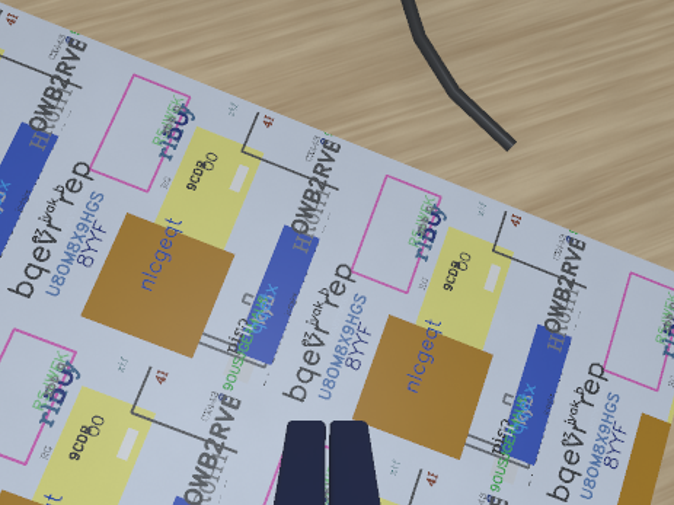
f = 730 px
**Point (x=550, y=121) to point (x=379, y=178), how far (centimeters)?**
7.5 cm

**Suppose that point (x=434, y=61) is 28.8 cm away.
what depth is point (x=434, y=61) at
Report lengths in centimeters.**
28.8 cm

